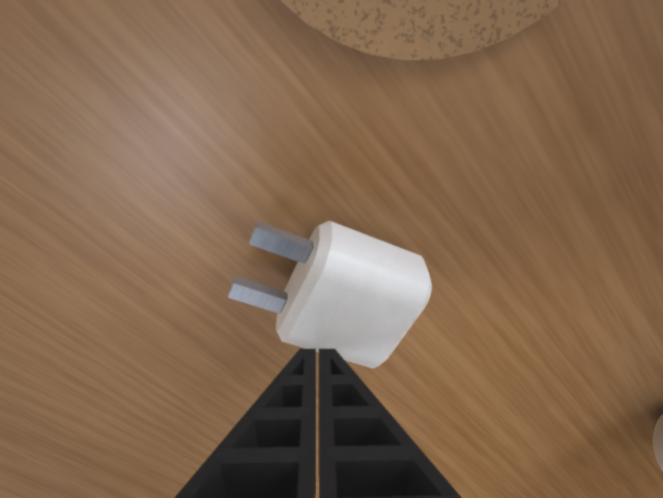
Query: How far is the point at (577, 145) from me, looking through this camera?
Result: around 12.6 cm
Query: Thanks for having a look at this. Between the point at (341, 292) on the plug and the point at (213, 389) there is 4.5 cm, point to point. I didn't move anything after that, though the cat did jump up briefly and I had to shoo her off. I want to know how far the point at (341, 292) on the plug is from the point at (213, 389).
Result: 4.5 cm
